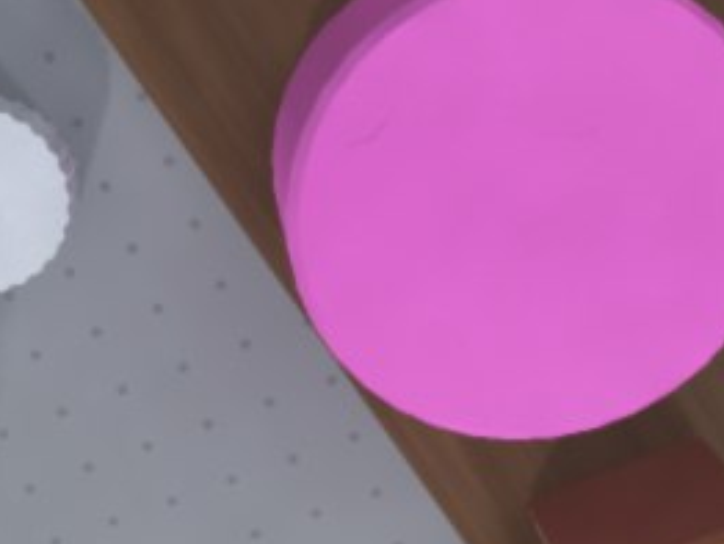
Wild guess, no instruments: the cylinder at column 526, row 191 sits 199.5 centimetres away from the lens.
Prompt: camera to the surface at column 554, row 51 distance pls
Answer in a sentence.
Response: I'd say 13.4 centimetres.

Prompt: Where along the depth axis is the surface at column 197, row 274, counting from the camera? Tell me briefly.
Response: Roughly 17.6 centimetres from the viewpoint.

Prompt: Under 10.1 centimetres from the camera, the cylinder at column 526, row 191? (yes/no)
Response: No.

